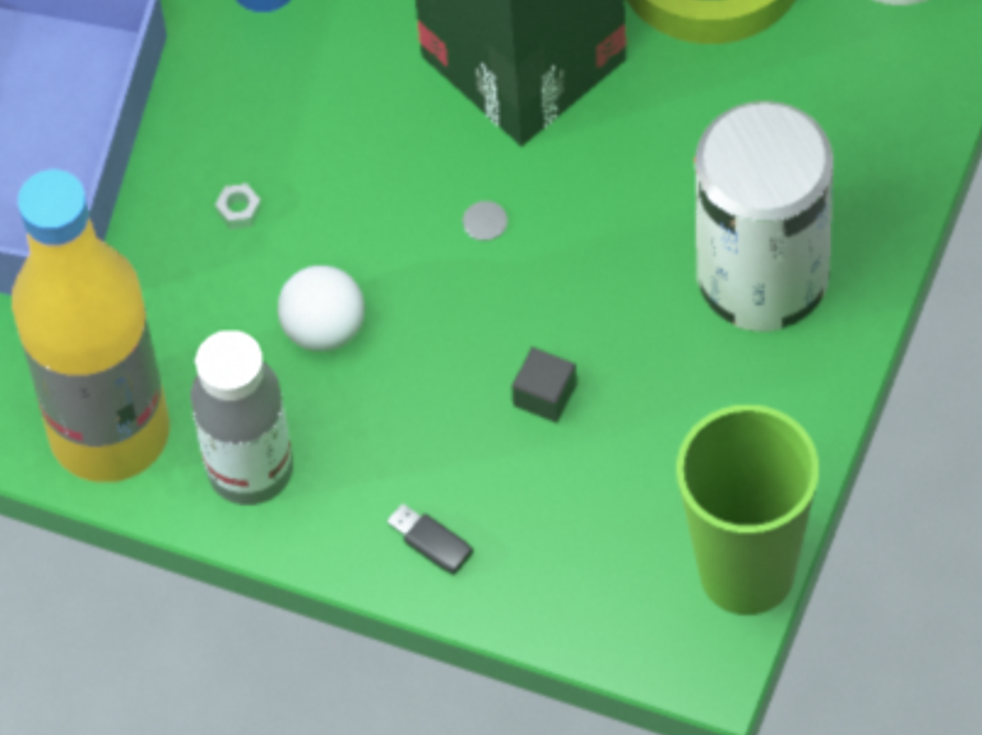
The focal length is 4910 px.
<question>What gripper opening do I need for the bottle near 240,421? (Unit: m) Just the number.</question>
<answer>0.04</answer>
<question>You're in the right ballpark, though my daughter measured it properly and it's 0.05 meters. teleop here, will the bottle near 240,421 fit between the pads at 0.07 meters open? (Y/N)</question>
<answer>Y</answer>
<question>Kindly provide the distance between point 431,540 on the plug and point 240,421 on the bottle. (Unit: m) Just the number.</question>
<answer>0.15</answer>
